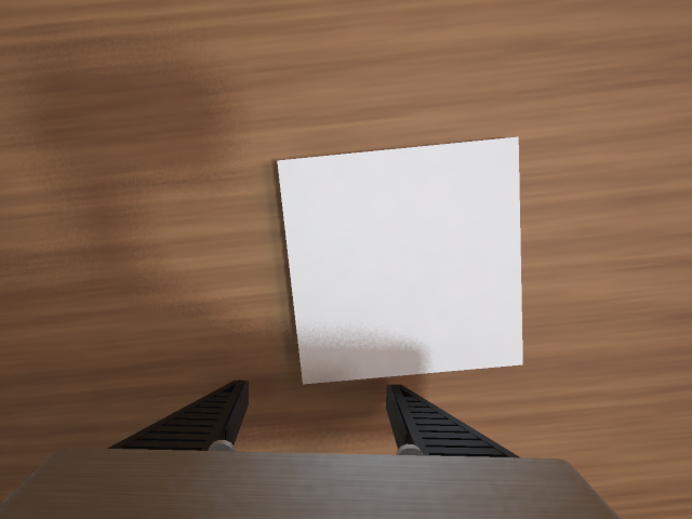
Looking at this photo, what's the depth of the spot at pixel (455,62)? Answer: 11.9 cm
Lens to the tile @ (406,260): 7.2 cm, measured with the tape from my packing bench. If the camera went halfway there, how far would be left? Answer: 3.6 cm
